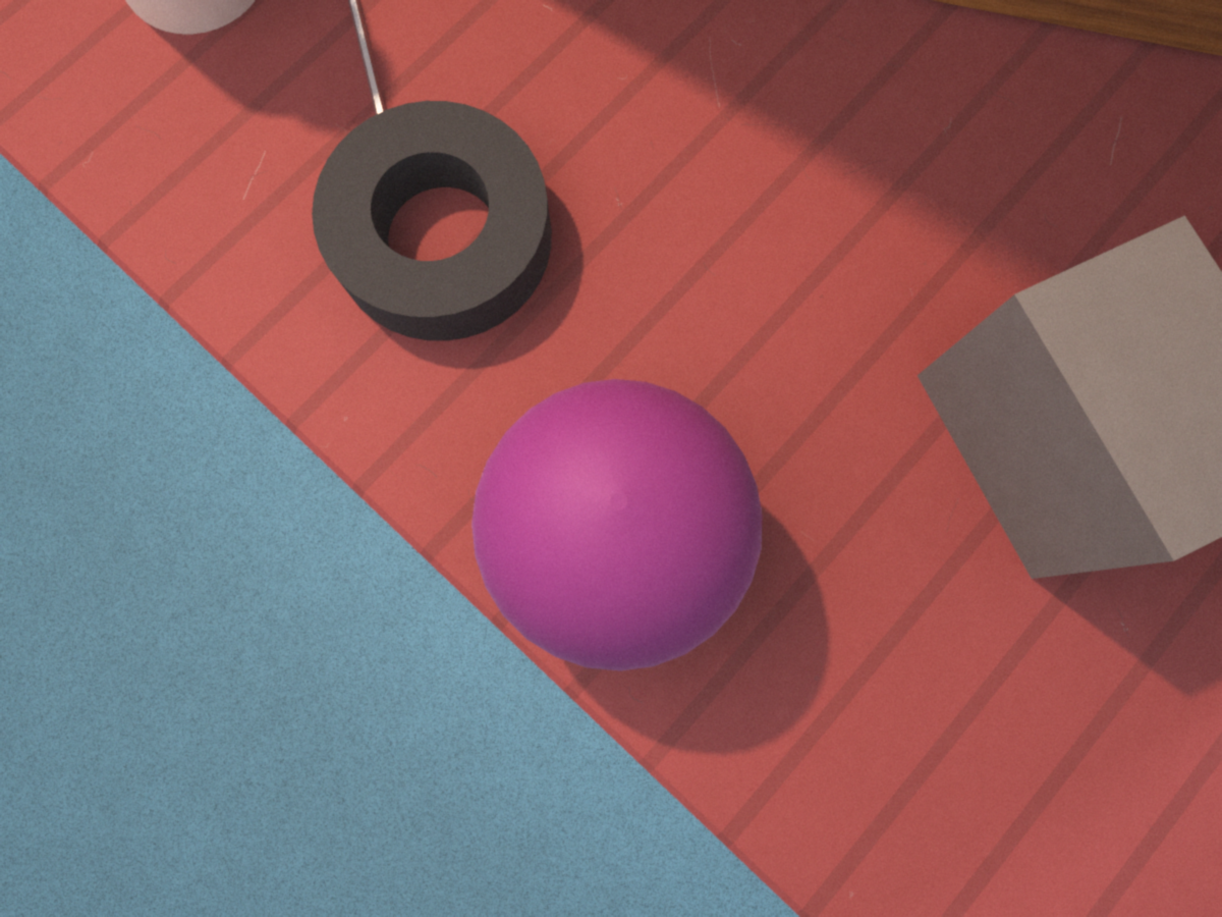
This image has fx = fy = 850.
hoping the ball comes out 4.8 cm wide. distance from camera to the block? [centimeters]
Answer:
17.8
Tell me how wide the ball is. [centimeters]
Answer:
6.2
